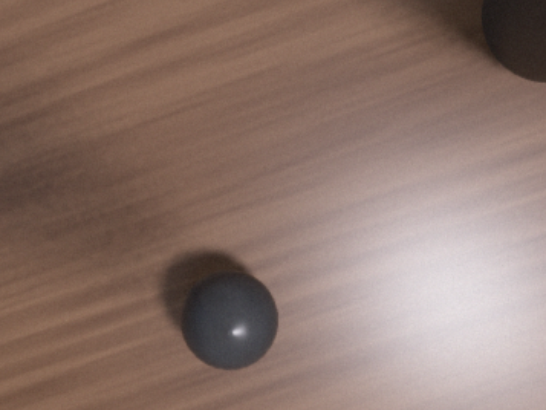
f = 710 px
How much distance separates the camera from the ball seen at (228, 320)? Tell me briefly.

About 26.9 cm.

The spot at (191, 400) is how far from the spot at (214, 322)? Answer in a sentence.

It comes to 6 cm.

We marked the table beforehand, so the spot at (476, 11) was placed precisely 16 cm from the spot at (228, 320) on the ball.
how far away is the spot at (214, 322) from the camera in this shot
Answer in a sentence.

It's 26.1 cm away.

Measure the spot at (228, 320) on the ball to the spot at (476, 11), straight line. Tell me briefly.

Straight line: 16 cm.

